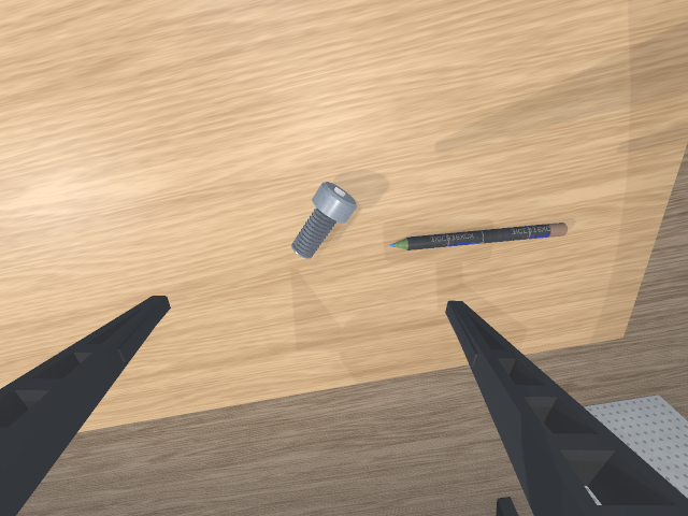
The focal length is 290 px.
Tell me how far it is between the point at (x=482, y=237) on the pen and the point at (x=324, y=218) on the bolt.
0.105 metres
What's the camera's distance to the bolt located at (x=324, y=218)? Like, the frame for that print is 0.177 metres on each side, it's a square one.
0.172 metres
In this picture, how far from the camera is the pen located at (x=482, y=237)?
0.193 metres
